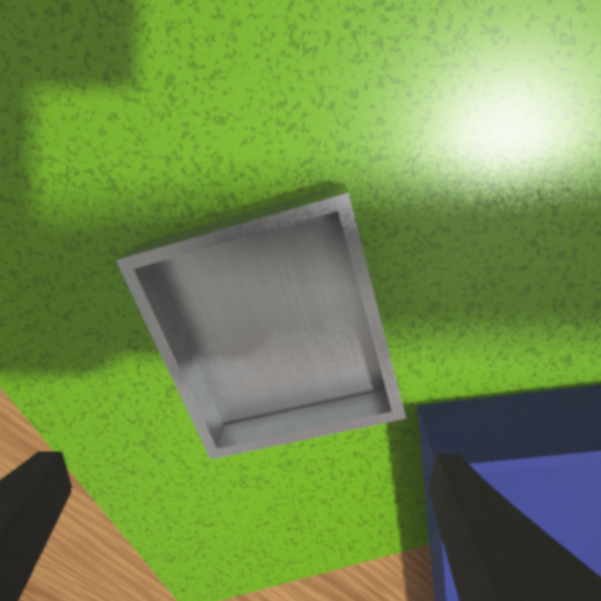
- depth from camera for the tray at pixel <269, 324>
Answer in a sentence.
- The depth is 185 mm.
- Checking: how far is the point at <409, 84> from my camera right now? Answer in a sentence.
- The camera is 151 mm from the point at <409, 84>.
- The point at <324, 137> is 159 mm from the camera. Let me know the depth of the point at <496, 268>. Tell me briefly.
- 175 mm.
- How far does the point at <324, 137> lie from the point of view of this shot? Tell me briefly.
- From what you told me, 159 mm.
